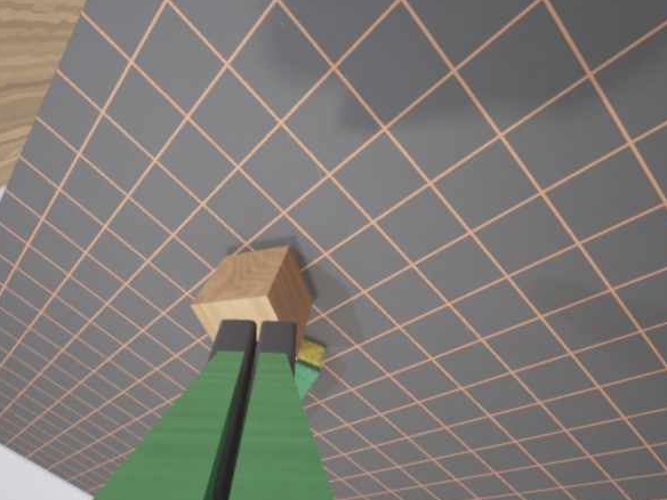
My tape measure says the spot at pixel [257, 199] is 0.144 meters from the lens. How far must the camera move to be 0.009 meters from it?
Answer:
0.135 meters
